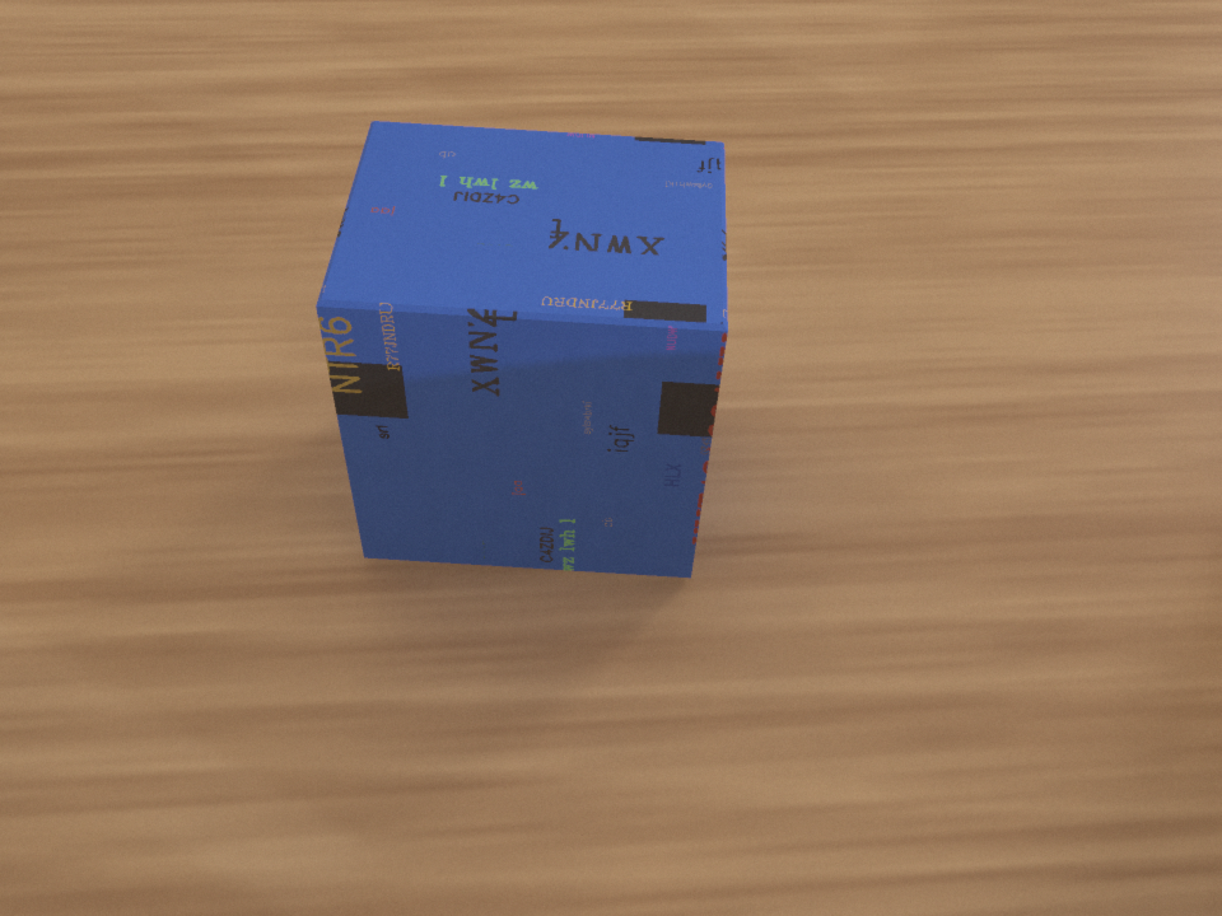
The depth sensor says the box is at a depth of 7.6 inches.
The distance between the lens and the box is 7.6 inches.
